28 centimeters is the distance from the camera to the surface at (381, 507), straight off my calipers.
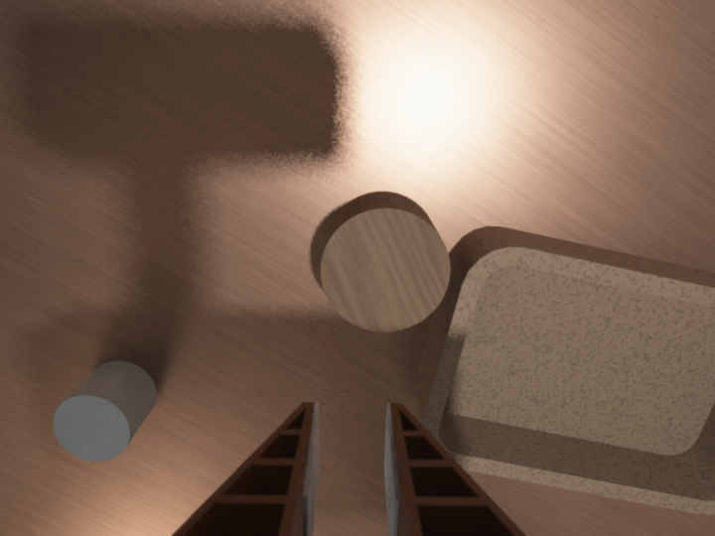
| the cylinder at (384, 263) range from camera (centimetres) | 20 |
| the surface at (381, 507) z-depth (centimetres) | 28 |
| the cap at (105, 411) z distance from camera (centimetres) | 23 |
